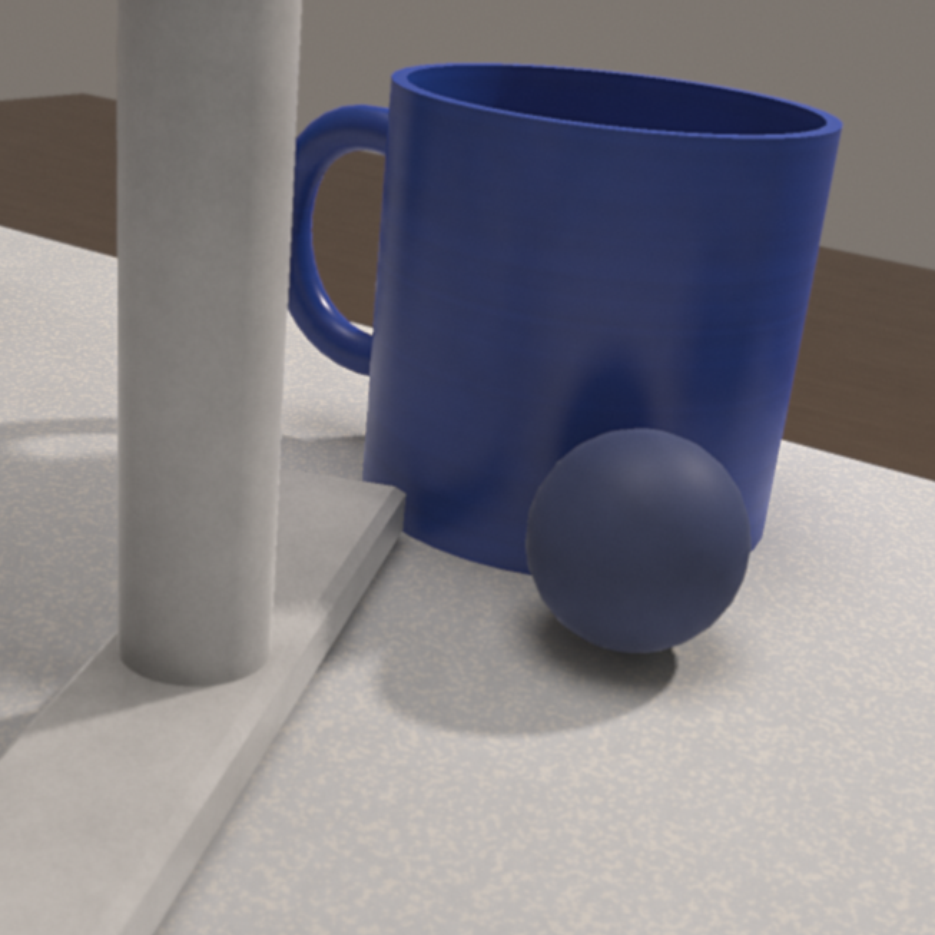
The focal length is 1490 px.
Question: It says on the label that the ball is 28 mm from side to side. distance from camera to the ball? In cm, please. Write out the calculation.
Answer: Real size = 2.8 cm (as stated)
Edges: (526, 541), (751, 541)
Size in pixels = 751 - 526 = 225 px
Depth = focal length · real size / size in pixels = 1490 · 2.8 / 225 = 18.5 cm
